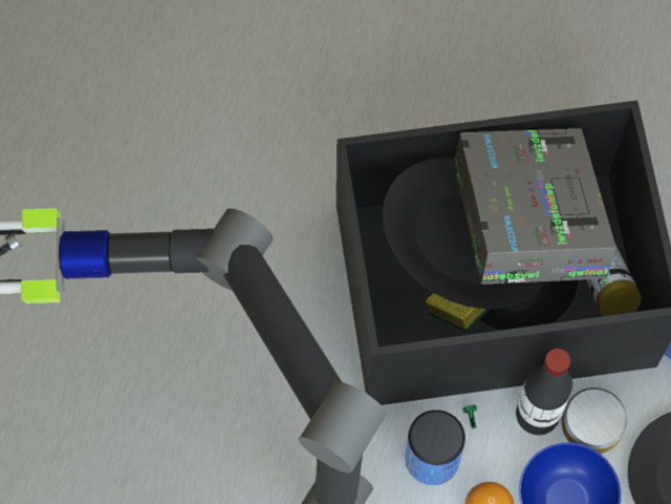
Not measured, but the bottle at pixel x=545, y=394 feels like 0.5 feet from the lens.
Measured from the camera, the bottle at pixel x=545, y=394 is 7.7 feet away.
